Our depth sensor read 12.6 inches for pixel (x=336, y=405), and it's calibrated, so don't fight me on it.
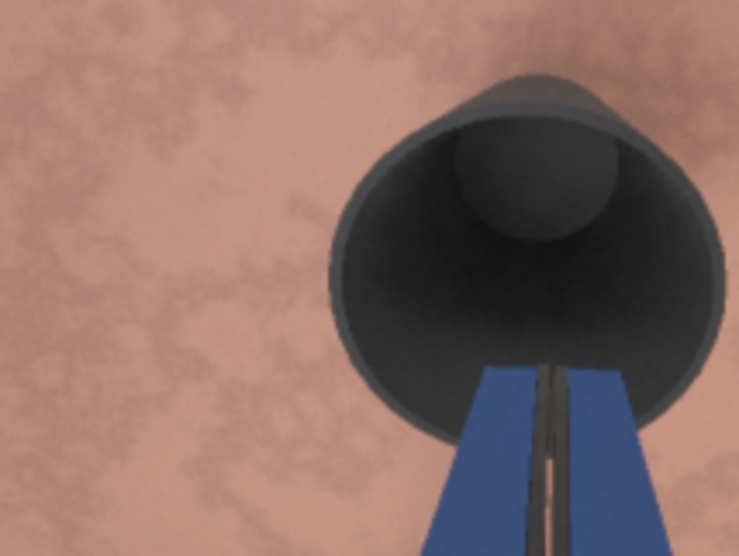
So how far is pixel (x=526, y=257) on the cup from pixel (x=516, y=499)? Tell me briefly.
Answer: Straight line: 7.4 inches.
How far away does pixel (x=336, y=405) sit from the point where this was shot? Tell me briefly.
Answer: It's 12.6 inches away.
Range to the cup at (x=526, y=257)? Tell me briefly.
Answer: That's 10.1 inches.
